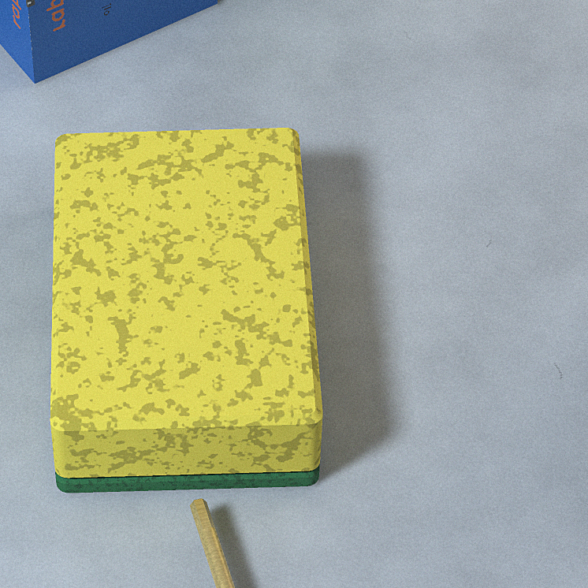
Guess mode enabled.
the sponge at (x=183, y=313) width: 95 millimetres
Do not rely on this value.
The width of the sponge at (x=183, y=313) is 72 millimetres.
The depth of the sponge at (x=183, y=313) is 596 millimetres.
